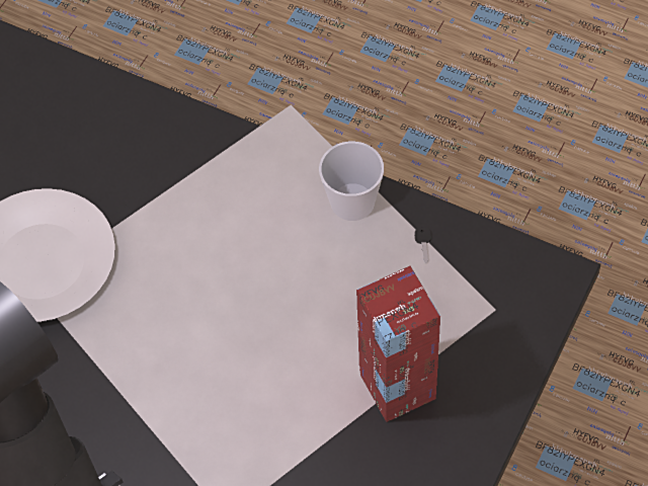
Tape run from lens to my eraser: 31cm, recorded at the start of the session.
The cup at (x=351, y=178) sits 214cm from the camera.
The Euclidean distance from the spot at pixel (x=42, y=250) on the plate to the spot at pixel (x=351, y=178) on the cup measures 41cm.
